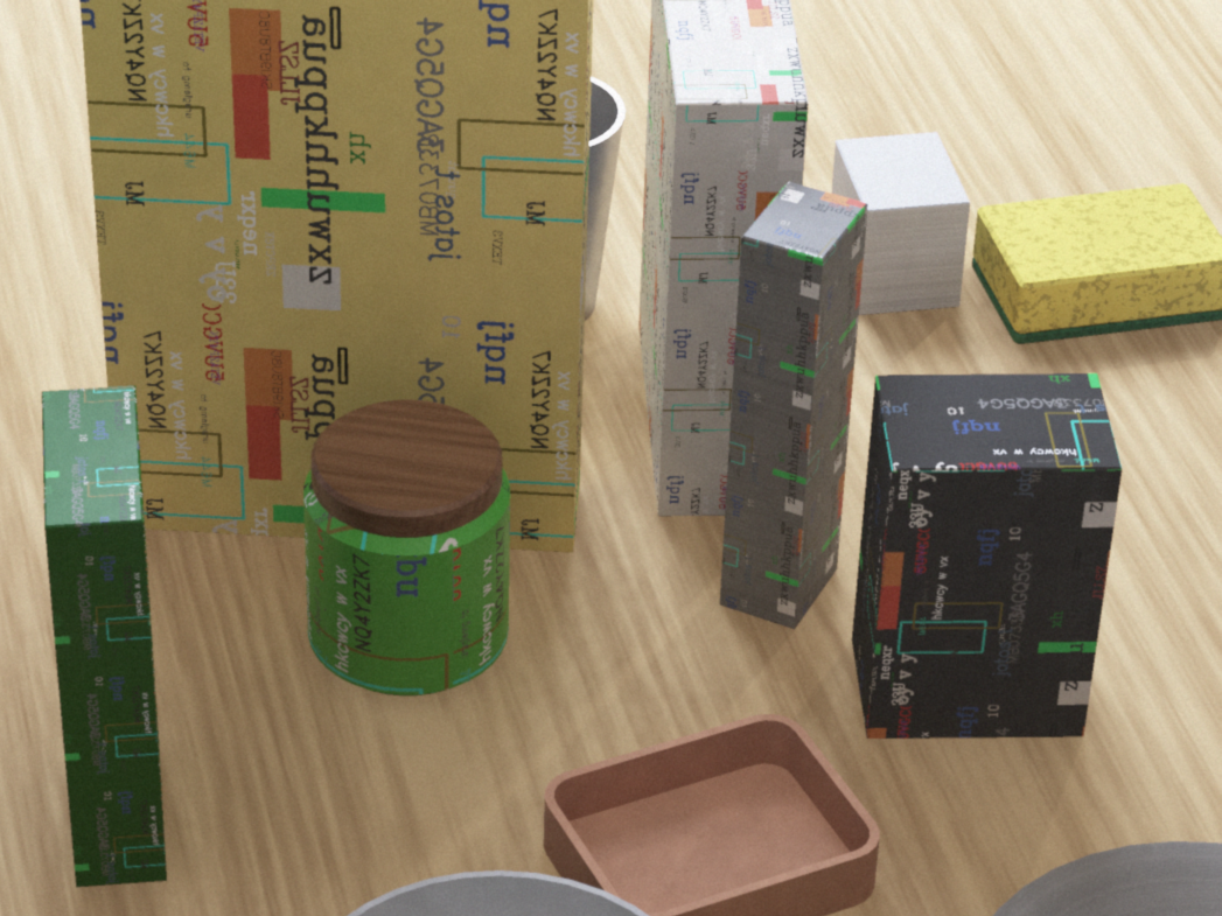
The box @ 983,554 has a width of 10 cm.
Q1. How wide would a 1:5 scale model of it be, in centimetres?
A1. 2

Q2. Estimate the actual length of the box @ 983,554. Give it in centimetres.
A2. 15

